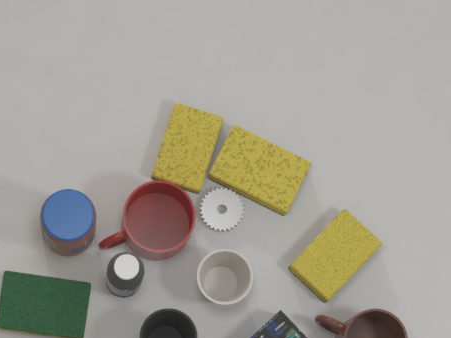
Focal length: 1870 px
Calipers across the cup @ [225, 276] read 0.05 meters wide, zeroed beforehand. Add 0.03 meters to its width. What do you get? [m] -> 0.08 meters
